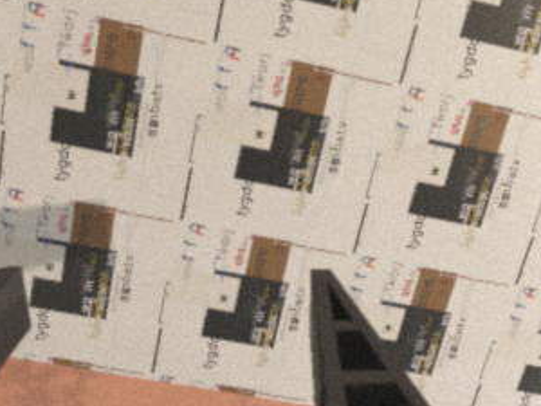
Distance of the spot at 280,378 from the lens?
22.7 cm

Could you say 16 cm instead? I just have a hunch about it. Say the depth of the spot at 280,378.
22.7 cm

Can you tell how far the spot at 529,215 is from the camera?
20.4 cm

